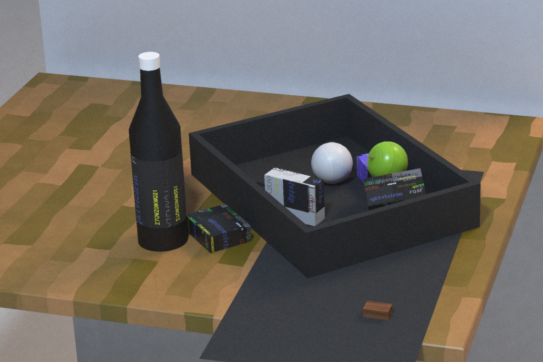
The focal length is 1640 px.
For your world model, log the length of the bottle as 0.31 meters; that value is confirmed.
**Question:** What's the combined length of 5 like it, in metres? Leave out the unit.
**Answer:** 1.55

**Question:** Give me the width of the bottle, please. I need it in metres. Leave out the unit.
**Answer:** 0.08

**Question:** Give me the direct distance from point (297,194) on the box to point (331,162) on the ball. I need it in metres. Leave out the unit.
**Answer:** 0.12

